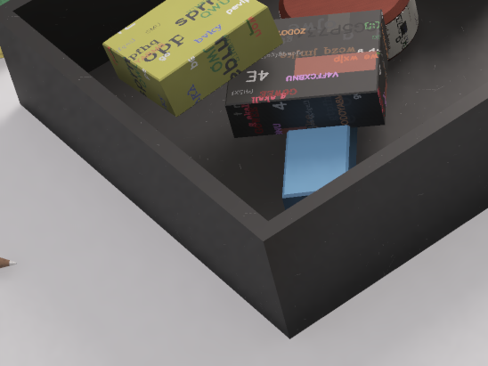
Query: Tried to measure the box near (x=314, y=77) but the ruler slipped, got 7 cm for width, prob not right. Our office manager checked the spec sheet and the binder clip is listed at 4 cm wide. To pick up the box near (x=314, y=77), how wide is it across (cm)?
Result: roughly 9 cm
